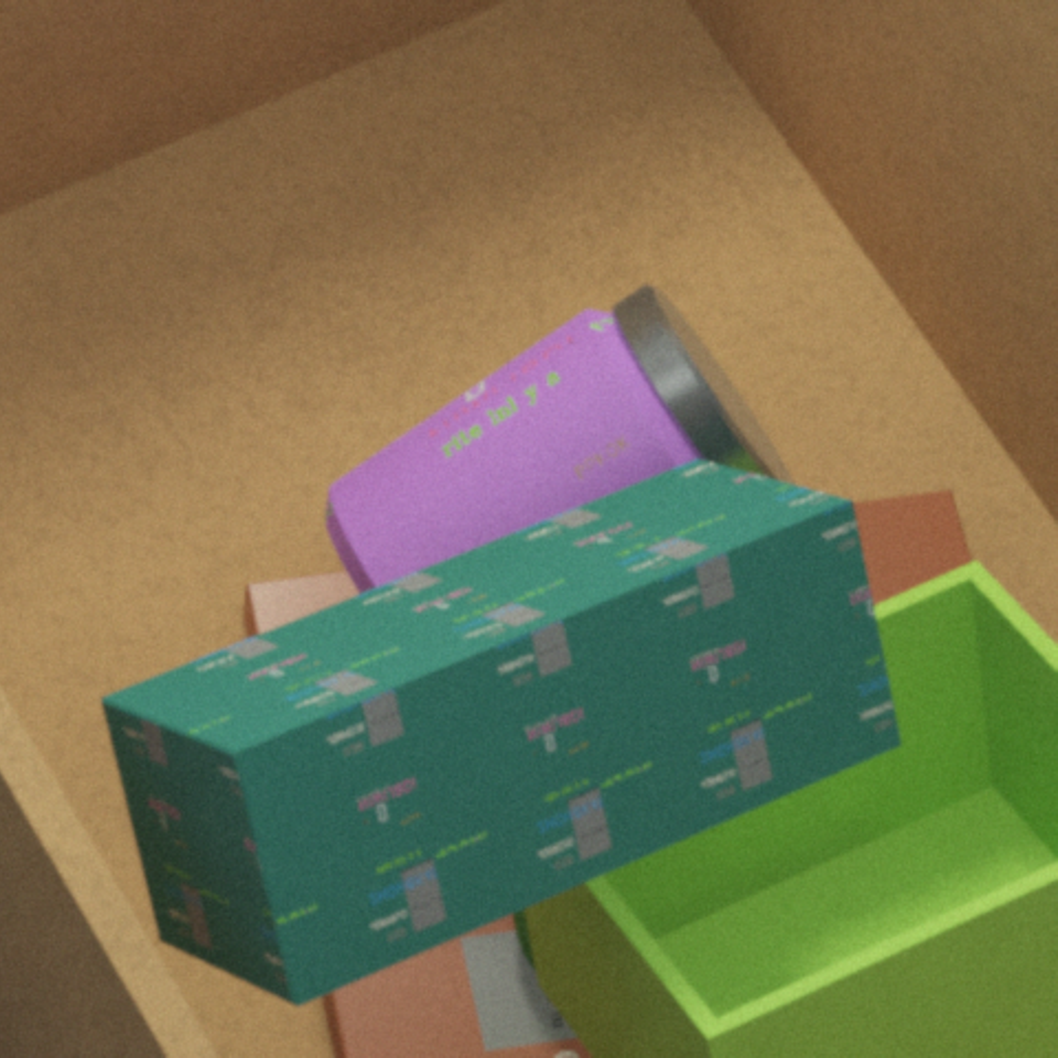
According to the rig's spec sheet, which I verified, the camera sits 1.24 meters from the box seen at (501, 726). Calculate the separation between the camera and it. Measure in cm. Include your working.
Depth = 124.0 cm (your figure)
Answer: 124.0 cm
